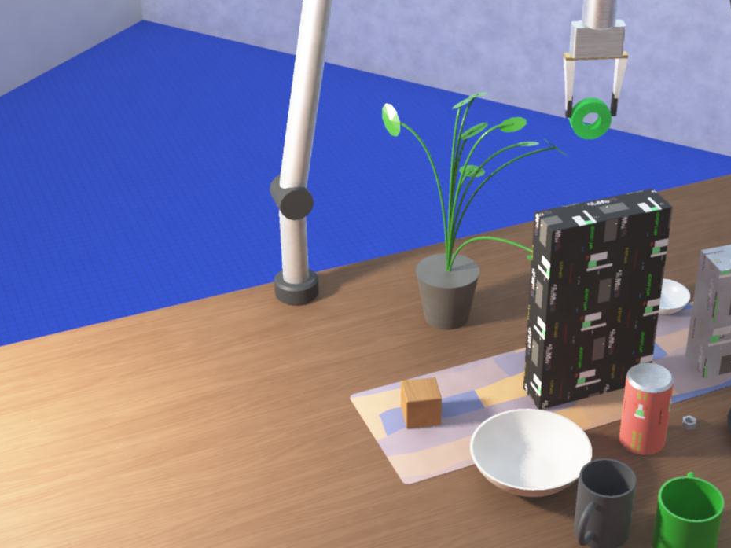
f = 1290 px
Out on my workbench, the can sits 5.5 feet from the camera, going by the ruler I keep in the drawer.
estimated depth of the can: 5.5 feet.
